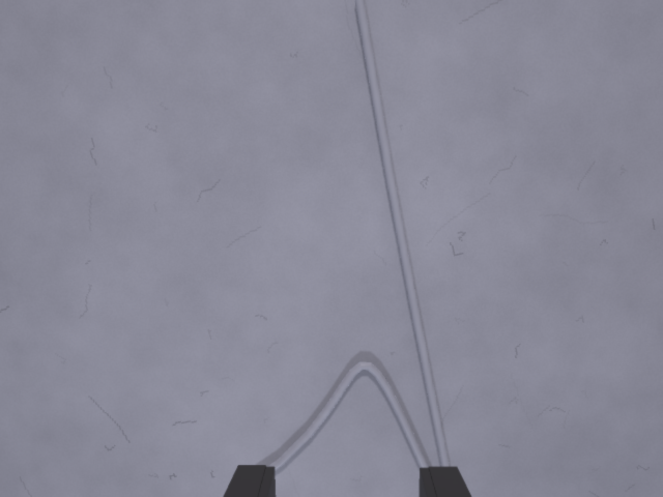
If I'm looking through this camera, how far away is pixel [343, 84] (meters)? That's 0.21 meters.
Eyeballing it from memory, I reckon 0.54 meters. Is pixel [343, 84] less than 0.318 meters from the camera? yes
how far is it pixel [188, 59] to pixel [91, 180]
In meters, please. That's roughly 0.072 meters.
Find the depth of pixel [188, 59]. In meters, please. That's 0.209 meters.
